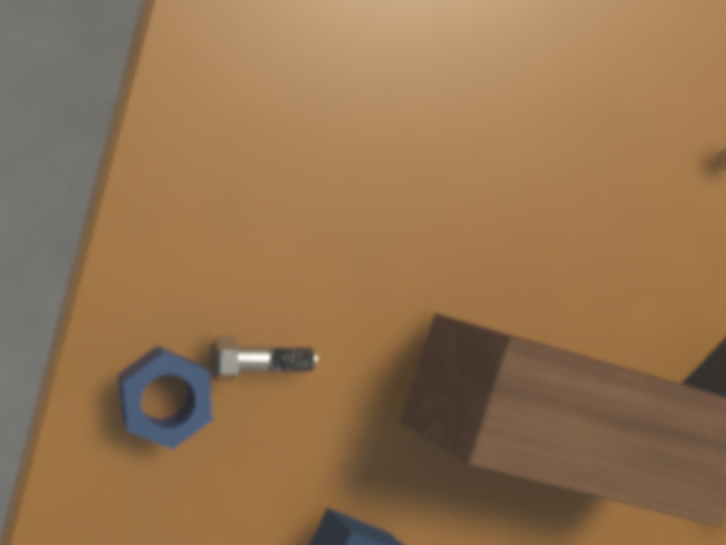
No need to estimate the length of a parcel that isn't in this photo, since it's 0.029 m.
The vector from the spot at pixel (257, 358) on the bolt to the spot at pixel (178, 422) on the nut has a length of 0.04 m.
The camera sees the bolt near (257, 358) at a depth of 0.39 m.
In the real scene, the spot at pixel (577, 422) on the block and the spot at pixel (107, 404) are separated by 0.17 m, point to point.
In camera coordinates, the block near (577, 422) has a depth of 0.38 m.
